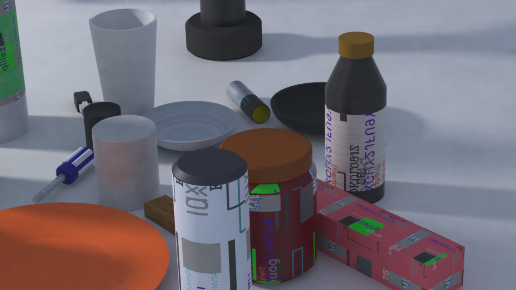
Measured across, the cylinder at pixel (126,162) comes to 2.1 in.
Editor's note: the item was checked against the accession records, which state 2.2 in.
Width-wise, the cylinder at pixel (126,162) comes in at 2.2 in.
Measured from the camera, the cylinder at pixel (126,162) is 42.5 in away.
